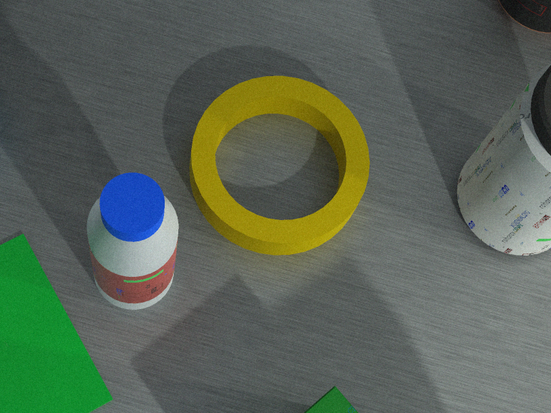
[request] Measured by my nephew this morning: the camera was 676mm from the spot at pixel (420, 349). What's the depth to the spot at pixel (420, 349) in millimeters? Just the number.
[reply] 676
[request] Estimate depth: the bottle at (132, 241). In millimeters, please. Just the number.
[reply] 555
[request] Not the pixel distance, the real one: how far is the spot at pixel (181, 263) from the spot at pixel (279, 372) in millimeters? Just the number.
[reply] 92
